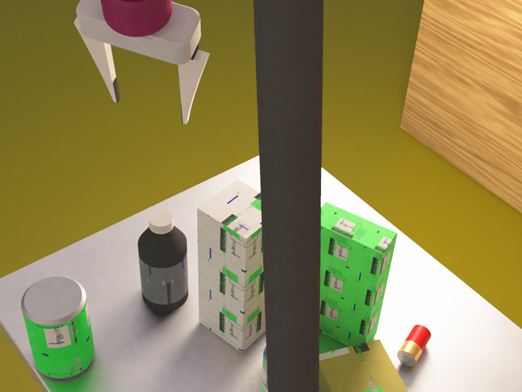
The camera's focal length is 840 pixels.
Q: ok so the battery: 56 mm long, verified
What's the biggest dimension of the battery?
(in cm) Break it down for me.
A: Real span = 5.6 cm (as stated)
Answer: 5.6 cm
